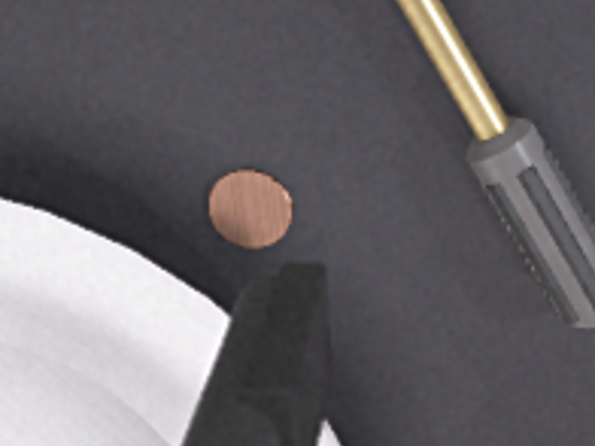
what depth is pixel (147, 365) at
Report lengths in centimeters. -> 30.1 cm
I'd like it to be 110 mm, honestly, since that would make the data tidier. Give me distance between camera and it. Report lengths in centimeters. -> 30.1 cm
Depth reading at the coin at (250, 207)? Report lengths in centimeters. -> 28.3 cm
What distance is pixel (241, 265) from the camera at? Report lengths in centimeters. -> 29.4 cm
